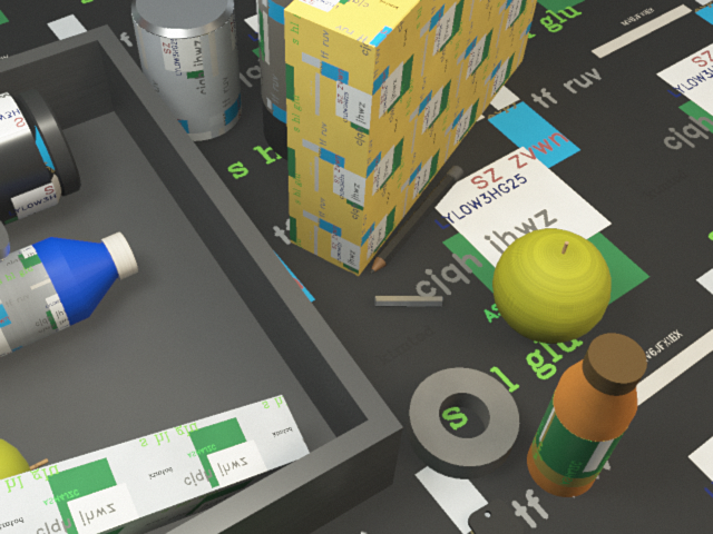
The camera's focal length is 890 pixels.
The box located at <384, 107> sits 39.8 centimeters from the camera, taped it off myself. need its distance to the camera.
39.8 centimeters

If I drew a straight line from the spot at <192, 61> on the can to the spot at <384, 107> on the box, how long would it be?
13.9 centimeters

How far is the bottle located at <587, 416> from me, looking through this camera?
35.4 centimeters

